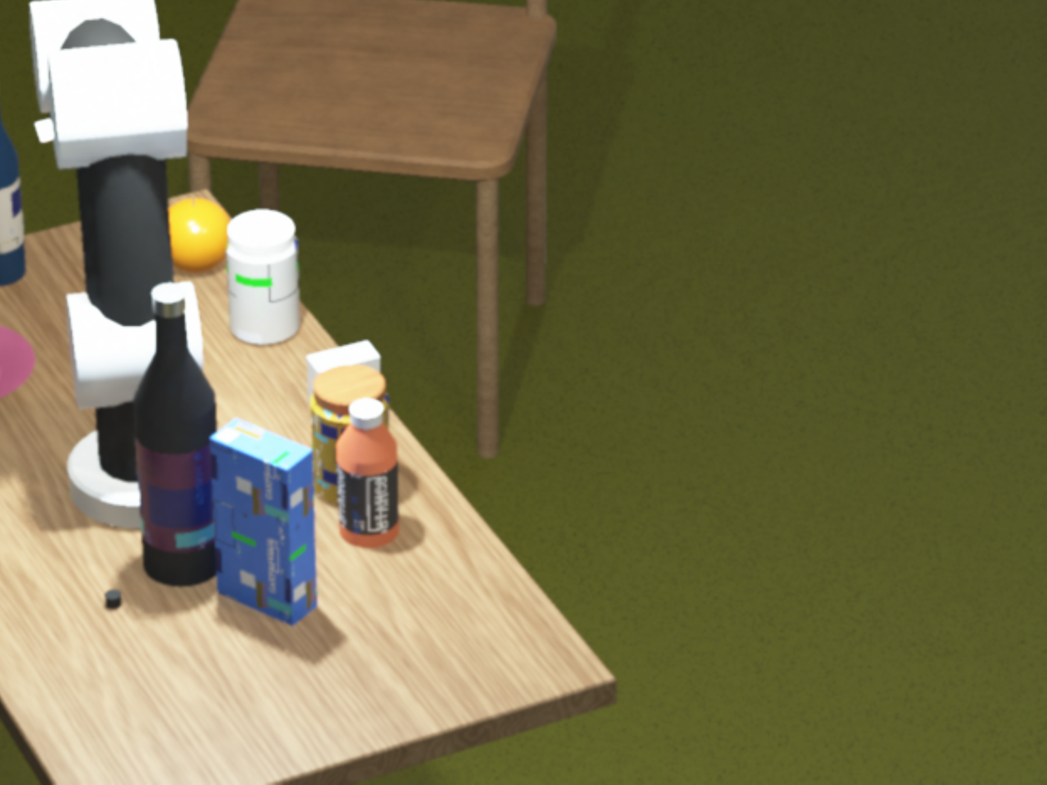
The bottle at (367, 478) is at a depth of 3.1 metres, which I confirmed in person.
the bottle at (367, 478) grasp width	0.04 metres
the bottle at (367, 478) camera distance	3.1 metres
